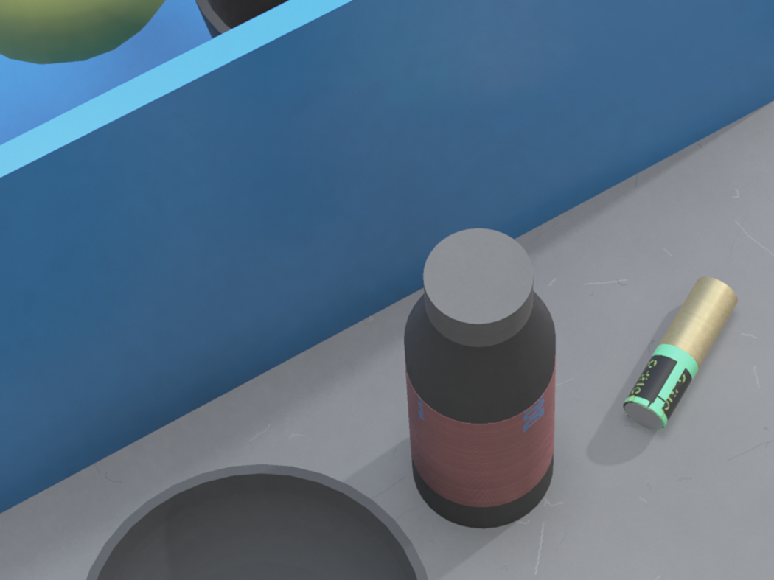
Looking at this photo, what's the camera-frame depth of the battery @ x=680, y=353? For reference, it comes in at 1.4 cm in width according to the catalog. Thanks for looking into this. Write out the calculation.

Physical size: about 1.4 cm, as given
Edges: (660, 341), (700, 365)
Size in pixels = sqrt((700 - 660)^2 + (365 - 341)^2) = 47 px
Focal length: about 3250 px
Distance from the camera = focal length * physical size / size in pixels = 3250 * 1.4 / 47 = 96.8 cm
